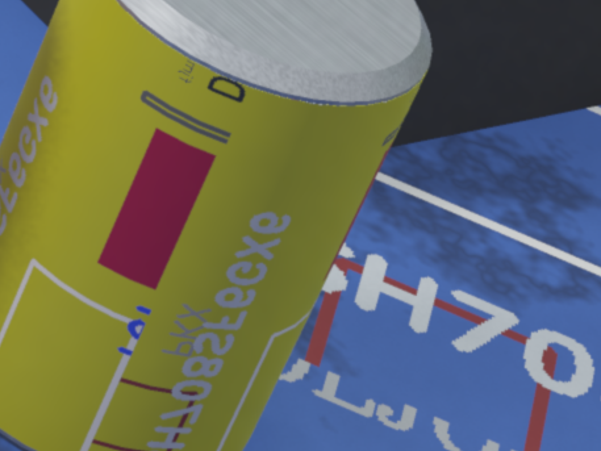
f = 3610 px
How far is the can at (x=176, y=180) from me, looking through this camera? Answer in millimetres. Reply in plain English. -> The z-distance from the camera to the can at (x=176, y=180) is 710 millimeters.
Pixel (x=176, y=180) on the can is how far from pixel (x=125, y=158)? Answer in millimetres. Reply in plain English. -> The straight-line distance between pixel (x=176, y=180) on the can and pixel (x=125, y=158) is 11 millimeters.
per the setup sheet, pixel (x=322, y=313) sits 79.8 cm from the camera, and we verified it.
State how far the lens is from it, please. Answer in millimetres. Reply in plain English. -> Relative to the camera, pixel (x=322, y=313) sits at a depth of 798 millimeters.
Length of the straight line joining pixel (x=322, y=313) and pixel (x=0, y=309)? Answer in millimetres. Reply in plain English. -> The direct distance between pixel (x=322, y=313) and pixel (x=0, y=309) works out to 113 millimeters.
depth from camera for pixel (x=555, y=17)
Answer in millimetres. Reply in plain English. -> Measured from the camera, pixel (x=555, y=17) is 876 millimeters away.
